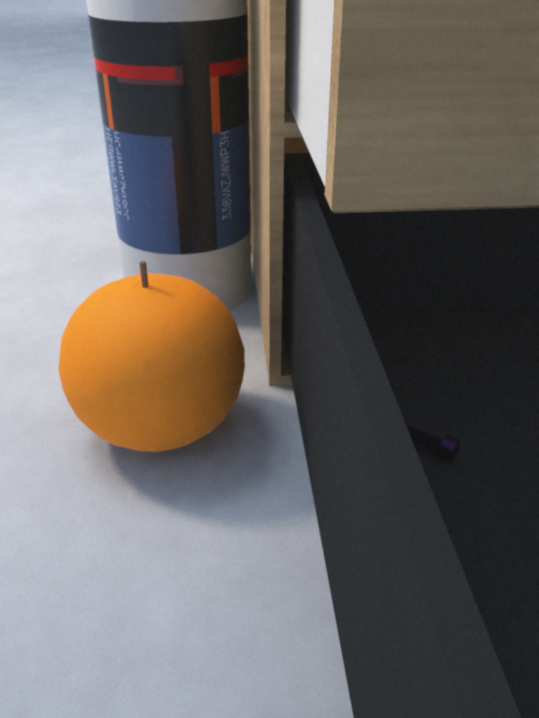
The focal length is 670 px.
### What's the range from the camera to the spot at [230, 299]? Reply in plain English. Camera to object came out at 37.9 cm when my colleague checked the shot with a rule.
The answer is 37.9 cm.

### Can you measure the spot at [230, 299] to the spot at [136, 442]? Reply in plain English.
Straight line: 14.3 cm.

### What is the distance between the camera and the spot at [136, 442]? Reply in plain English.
That's 25.6 cm.

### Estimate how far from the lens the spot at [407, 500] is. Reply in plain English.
The depth is 12.7 cm.

